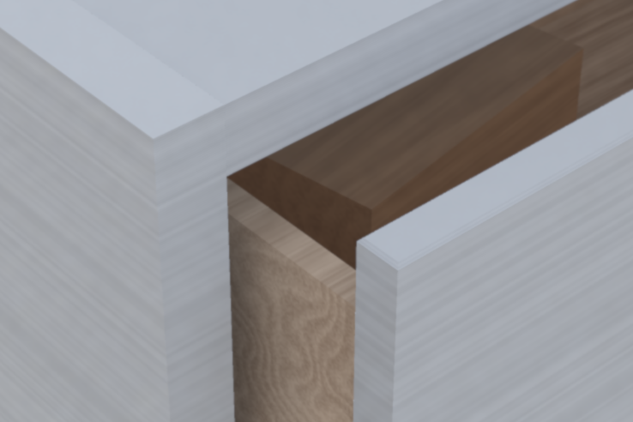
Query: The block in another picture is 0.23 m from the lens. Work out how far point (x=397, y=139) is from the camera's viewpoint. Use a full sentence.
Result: The camera is separated from point (x=397, y=139) by 0.49 m.
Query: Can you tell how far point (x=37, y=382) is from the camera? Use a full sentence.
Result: The camera is separated from point (x=37, y=382) by 0.48 m.
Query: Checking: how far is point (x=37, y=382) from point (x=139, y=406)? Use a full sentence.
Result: The vector from point (x=37, y=382) to point (x=139, y=406) has a length of 0.05 m.
